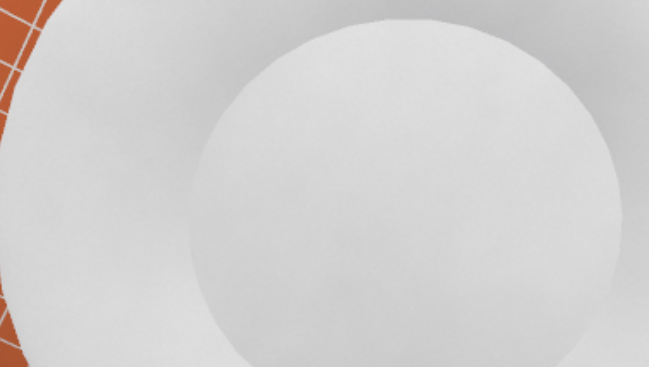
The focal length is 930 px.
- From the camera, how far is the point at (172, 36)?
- 8.3 inches.
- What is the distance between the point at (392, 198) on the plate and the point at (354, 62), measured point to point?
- 1.4 inches.
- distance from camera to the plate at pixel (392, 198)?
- 9 inches.
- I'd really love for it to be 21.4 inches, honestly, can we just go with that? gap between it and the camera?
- 9 inches.
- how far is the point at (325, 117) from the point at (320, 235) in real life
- 1.2 inches.
